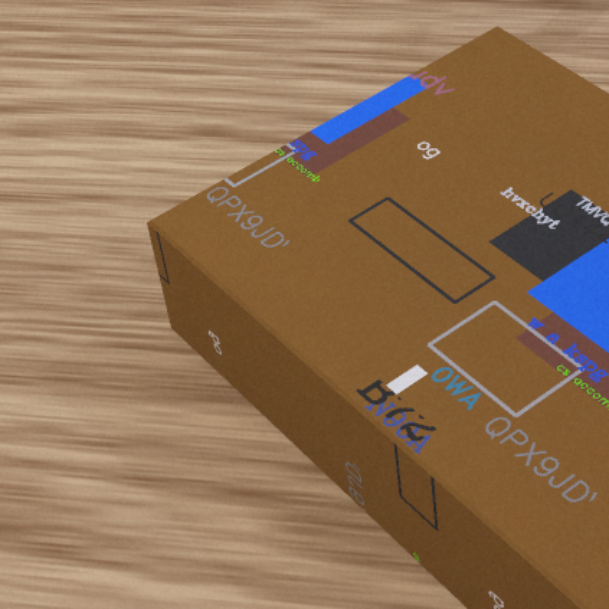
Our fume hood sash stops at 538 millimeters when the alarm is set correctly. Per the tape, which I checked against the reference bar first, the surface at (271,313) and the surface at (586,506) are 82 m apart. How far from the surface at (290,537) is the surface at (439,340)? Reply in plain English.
Around 54 millimeters.
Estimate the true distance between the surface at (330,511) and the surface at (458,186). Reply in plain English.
It comes to 78 millimeters.
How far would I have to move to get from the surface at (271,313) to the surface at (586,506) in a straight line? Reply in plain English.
Roughly 82 millimeters. The 82 m figure must have the wrong number or unit.
